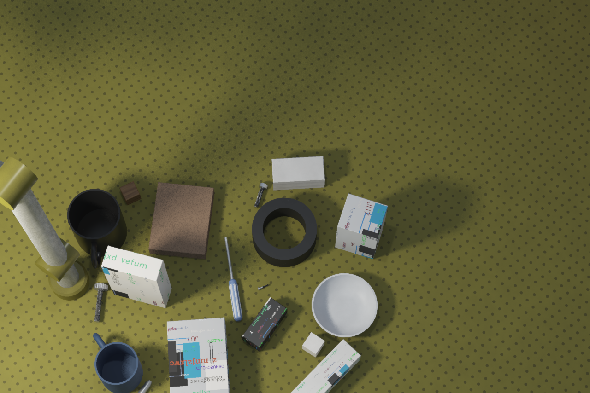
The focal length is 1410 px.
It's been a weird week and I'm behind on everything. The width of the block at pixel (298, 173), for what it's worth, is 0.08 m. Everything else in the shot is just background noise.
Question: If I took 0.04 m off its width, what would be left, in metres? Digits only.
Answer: 0.04

